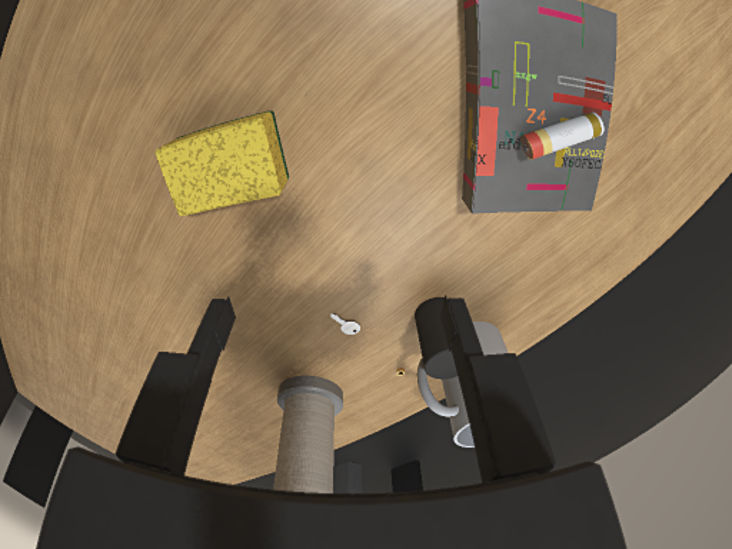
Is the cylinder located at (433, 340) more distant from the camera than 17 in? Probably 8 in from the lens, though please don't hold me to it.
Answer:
No.
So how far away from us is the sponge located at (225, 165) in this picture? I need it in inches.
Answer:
8 in.
